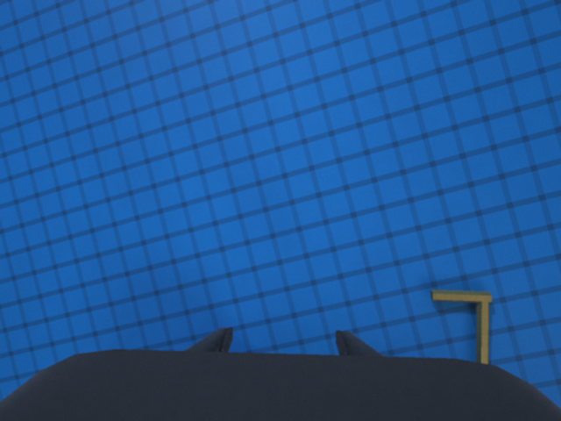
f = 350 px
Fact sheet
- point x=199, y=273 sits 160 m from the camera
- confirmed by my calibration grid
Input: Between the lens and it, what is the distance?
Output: About 158 mm, going by the photo. Is 160 m a typo?
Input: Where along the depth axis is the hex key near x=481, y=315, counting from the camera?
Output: 137 mm.
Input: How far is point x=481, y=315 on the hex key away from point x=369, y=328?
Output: 44 mm.
